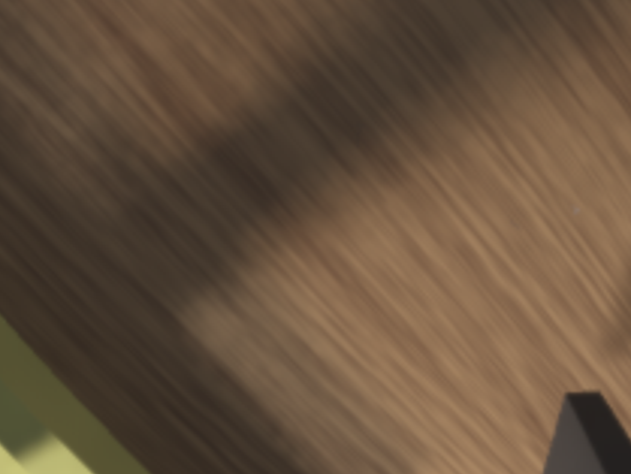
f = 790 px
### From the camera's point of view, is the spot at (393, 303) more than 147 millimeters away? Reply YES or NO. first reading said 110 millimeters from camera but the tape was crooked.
NO.

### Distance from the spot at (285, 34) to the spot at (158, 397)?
roughly 58 millimeters

